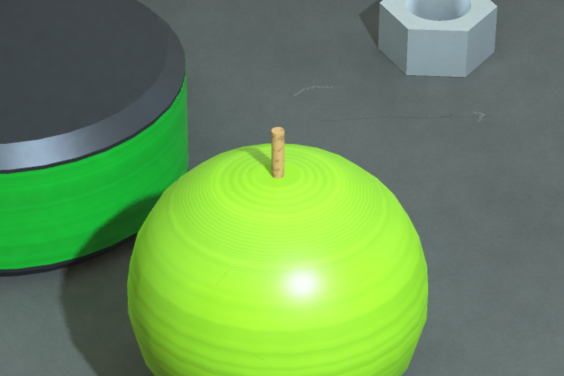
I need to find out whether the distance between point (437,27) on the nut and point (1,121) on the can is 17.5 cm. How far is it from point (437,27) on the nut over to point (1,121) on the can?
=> roughly 12.7 cm
